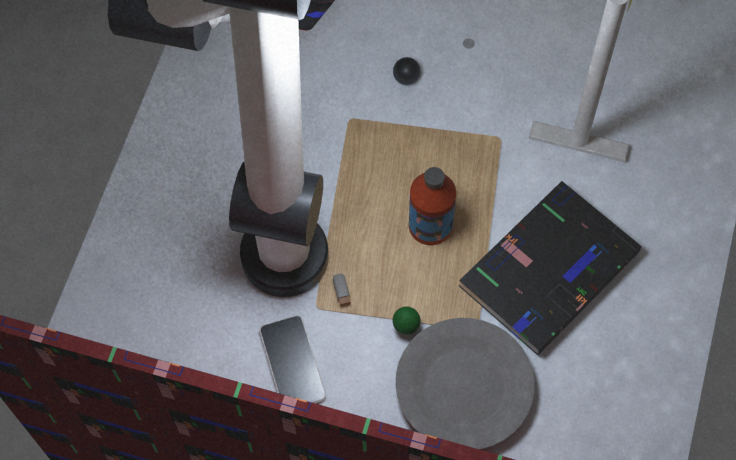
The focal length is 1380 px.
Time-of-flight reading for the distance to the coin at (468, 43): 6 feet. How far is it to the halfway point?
3 feet
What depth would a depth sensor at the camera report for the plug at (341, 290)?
around 5.5 feet
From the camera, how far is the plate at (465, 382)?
around 5.3 feet
